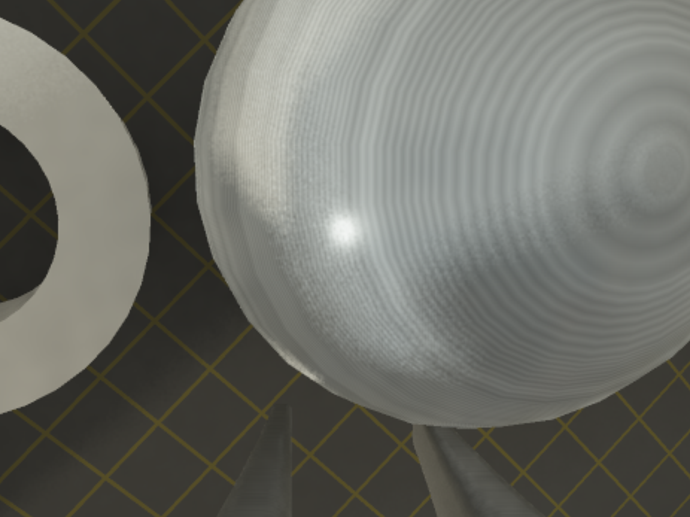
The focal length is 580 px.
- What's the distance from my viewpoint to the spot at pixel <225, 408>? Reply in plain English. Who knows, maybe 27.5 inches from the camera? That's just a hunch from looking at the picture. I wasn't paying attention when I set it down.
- I'd estimate 4.3 inches.
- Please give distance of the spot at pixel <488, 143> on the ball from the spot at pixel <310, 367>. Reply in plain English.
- approx 1.2 inches
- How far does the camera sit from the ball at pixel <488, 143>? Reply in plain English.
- 1.8 inches.
